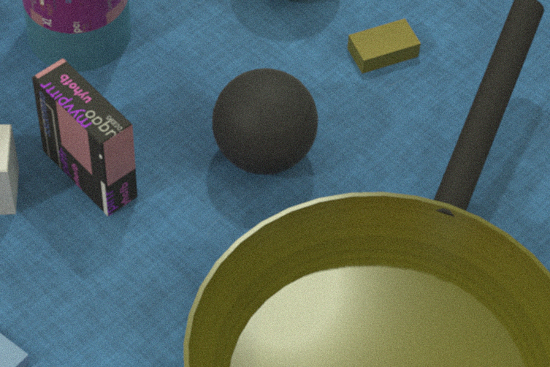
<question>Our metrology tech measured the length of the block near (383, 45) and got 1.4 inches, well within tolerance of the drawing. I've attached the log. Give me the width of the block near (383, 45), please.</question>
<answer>Roughly 0.9 inches</answer>
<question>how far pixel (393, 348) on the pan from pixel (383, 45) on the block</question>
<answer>Roughly 7 inches</answer>
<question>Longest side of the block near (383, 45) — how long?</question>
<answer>1.4 inches</answer>
